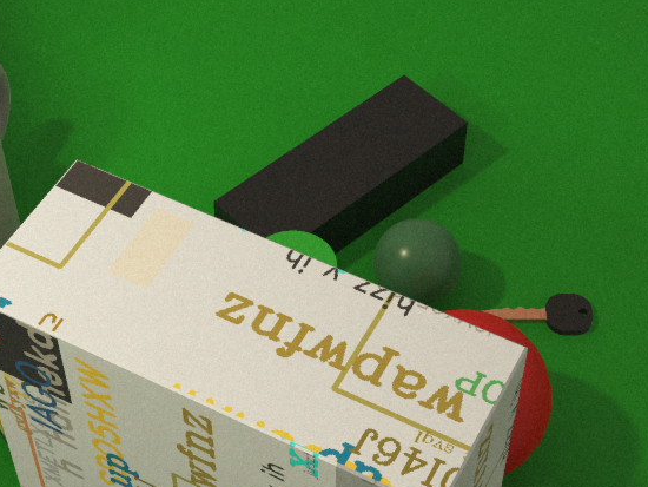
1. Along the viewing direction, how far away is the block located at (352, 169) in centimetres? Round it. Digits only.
69
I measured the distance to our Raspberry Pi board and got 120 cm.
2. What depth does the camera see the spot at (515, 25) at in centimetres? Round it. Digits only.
79
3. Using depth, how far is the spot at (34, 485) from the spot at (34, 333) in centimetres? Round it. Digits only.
10
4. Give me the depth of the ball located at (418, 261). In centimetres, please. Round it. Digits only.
65
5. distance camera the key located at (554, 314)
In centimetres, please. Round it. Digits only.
67
